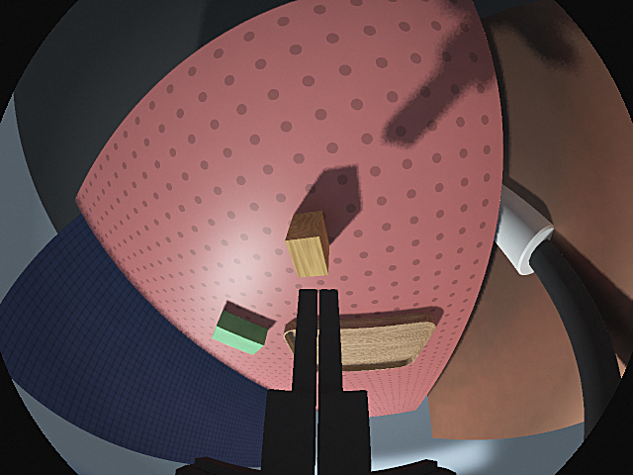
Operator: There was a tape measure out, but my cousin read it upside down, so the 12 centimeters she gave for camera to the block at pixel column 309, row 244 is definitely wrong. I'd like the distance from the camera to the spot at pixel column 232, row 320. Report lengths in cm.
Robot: Around 30.4 centimeters.
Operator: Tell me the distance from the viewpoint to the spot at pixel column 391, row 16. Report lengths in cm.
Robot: Around 8.5 centimeters.
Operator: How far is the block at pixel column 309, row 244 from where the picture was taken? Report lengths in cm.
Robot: Around 16.2 centimeters.
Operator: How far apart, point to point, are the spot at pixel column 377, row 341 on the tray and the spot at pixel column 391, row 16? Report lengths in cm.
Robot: Around 42.8 centimeters.
